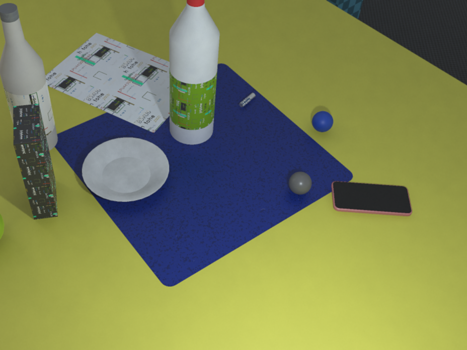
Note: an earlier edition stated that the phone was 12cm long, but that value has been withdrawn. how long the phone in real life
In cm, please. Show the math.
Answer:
Distance from the camera ~ 113.9 cm
Endpoints: (332, 195), (409, 201)
Span in pixels = sqrt((409 - 332)**2 + (201 - 195)**2) = 77 px
Focal length ~ 620 px
Real span = distance from the camera * span in pixels / focal length = 113.9 * 77 / 620 = 14.1 cm
